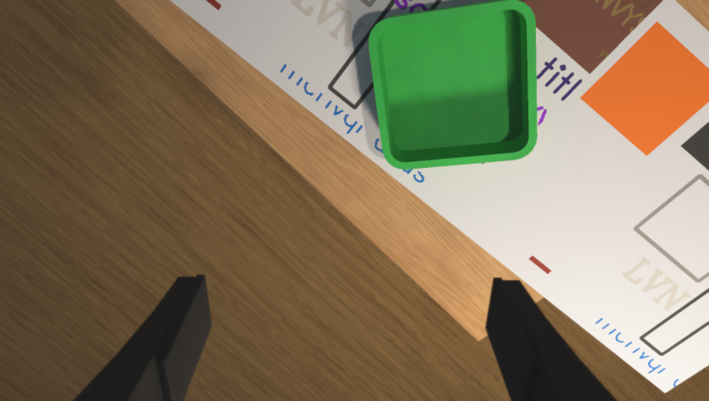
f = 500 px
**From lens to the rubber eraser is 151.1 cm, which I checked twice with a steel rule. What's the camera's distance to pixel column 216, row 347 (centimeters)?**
146.7 cm

